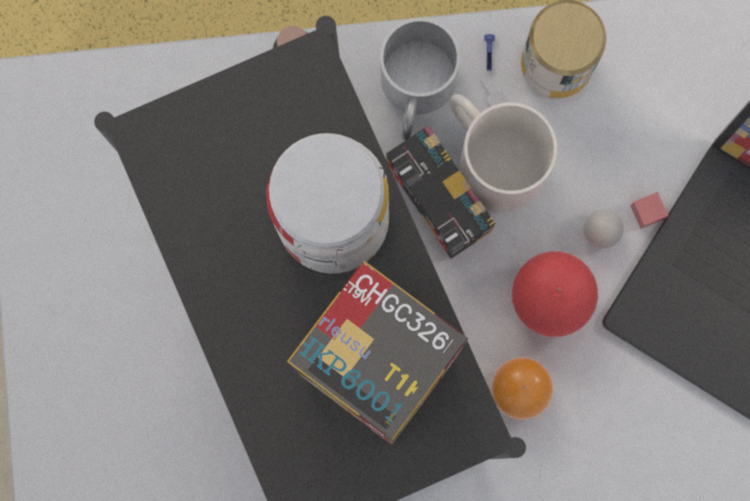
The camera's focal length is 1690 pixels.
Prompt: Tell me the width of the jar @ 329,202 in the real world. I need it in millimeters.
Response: around 76 mm

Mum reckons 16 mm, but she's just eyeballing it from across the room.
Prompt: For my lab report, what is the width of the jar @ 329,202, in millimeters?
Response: around 76 mm

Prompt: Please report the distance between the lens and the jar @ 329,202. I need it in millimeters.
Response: around 1024 mm

